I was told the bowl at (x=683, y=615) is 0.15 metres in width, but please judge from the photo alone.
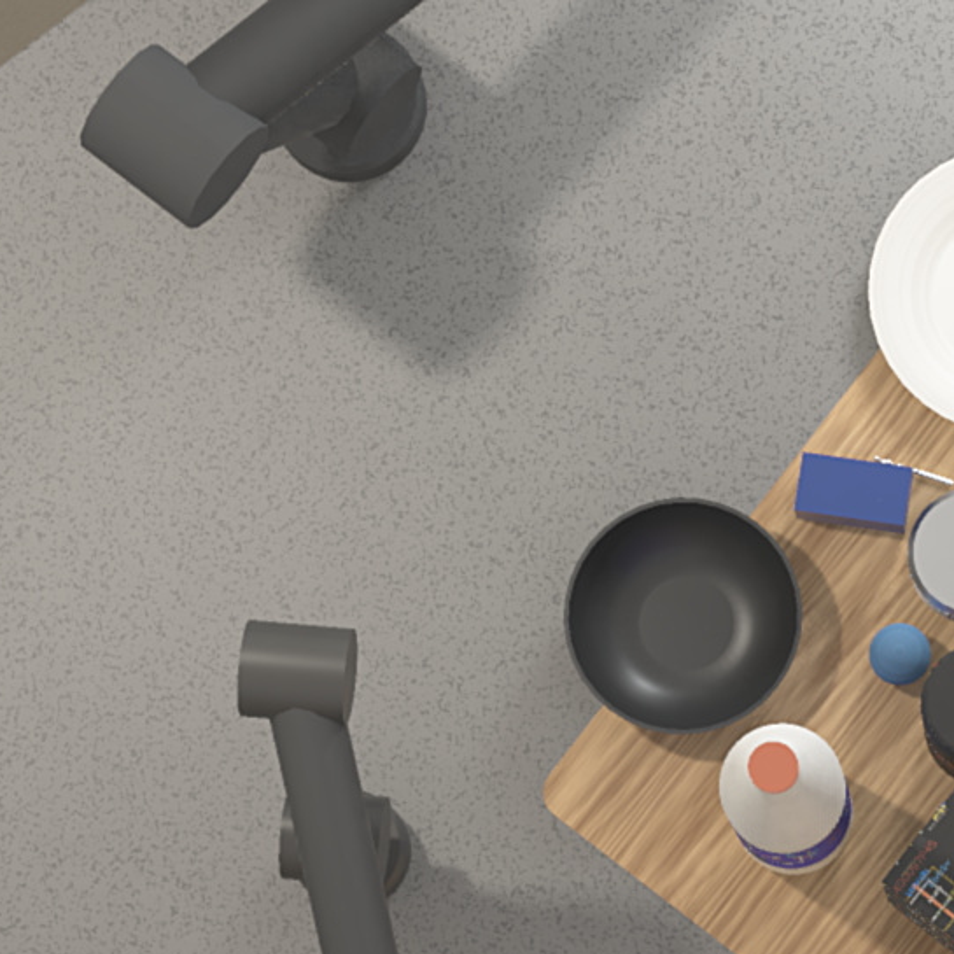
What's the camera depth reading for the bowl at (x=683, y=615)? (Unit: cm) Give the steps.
Physical span ≈ 15.1 cm
Opposite edges: (564, 616), (800, 616)
Apparent span = 800 - 564 = 236 px
Focal length ≈ 5930 px
Distance = focal length × physical span / apparent span = 5930 × 15.1 / 236 = 379.4 cm
